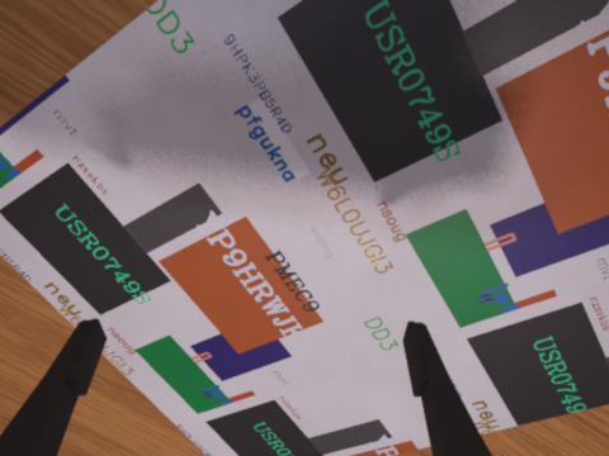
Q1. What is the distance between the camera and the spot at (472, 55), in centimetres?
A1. 12.9 cm

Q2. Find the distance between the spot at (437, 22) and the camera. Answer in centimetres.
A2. 12.6 cm

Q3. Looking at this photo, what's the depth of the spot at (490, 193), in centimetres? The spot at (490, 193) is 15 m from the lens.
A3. Roughly 14.8 cm. The 15 m figure must have the wrong number or unit.

